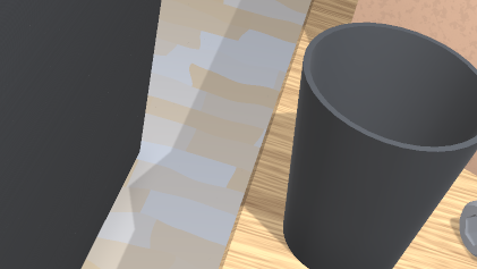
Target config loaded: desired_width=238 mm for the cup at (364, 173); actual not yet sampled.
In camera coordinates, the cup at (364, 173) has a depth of 387 mm.
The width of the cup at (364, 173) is 80 mm.
